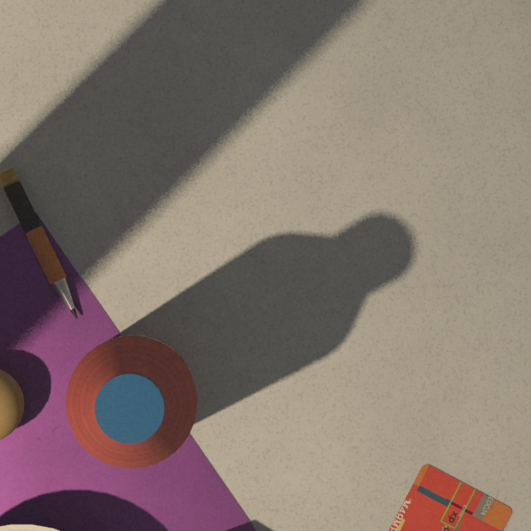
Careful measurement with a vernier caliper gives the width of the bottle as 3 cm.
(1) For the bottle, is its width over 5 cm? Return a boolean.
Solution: false
